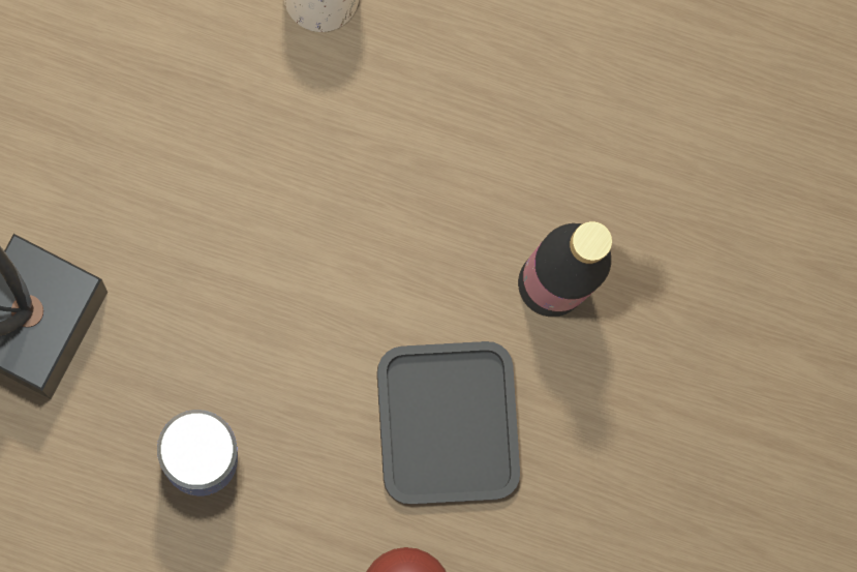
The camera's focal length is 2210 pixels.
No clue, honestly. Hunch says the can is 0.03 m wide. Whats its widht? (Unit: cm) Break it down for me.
Depth ≈ 181.5 cm
Opposite edges: (157, 452), (237, 452)
Size in pixels = 237 − 157 = 80 px
Actual size = depth × size in pixels / focal length = 181.5 × 80 / 2210 = 6.6 cm
